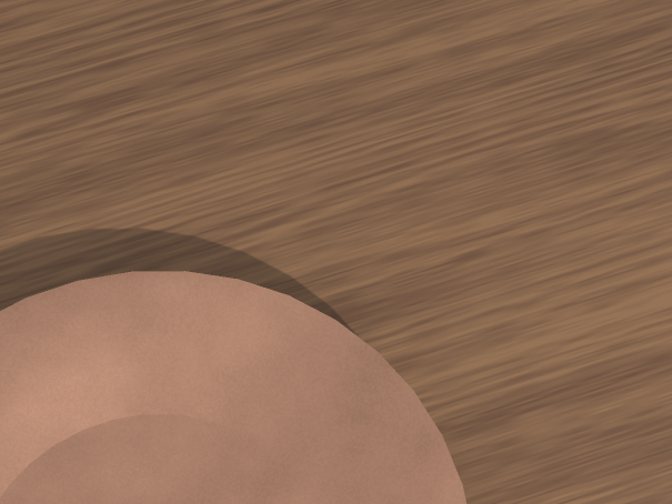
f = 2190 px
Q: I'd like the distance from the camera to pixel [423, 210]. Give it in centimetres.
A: 74.1
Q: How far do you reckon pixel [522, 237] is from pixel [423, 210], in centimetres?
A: 3.5
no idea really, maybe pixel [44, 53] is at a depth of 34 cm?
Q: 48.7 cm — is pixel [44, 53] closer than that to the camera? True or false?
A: false
